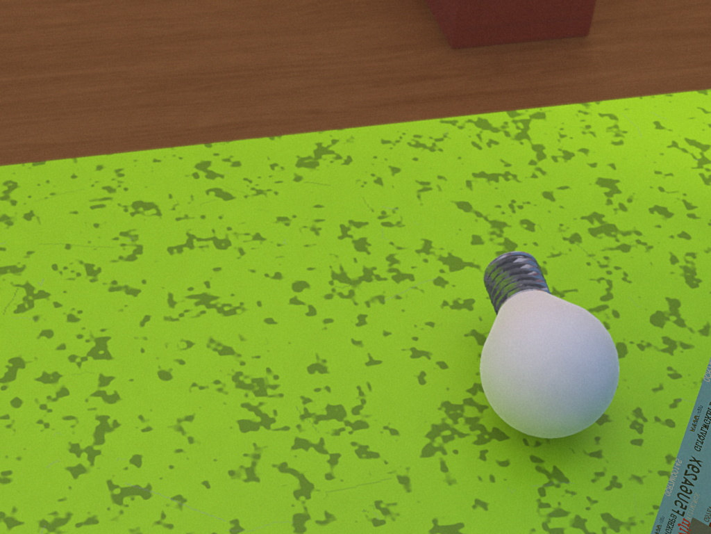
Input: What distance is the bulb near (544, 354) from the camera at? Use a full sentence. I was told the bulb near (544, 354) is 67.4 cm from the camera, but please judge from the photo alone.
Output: Along the camera's viewing axis, the bulb near (544, 354) is 61.1 cm out.
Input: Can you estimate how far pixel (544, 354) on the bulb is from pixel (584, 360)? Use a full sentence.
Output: From pixel (544, 354) on the bulb to pixel (584, 360) it is 1.6 cm.
